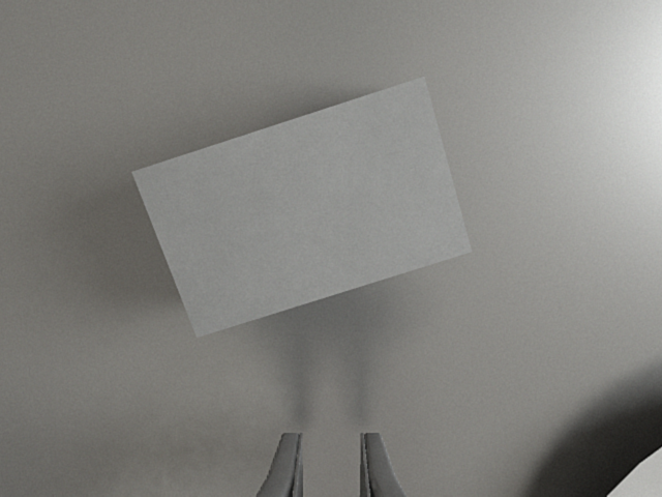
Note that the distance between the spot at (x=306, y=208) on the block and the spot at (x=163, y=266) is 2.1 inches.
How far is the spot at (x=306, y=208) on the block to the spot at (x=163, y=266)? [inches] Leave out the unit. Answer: 2.1
